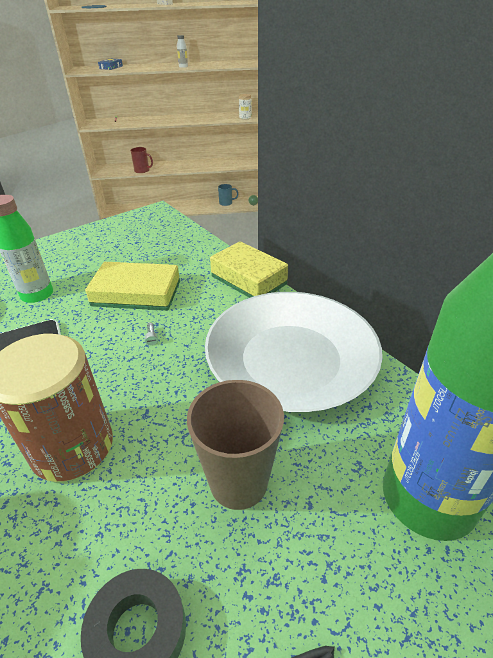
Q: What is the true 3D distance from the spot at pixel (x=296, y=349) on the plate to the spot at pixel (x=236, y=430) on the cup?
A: 15.3cm
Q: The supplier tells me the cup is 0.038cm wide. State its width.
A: It looks closer to 6.4cm, so I'd double-check that 0.038cm.
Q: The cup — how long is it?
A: 10cm
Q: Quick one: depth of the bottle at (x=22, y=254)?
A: 53.2cm
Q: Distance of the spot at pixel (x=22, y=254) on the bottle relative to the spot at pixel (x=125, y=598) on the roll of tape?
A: 40.8cm
